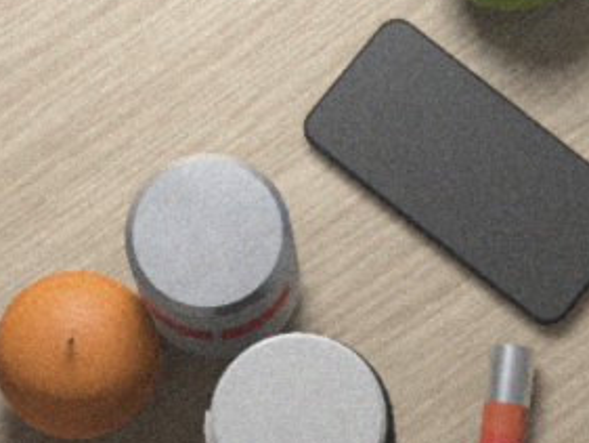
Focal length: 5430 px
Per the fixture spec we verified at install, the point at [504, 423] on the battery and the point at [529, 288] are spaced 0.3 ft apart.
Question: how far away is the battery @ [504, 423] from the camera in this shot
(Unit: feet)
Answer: about 11.1 ft

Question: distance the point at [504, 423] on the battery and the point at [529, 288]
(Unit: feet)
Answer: 0.3 ft

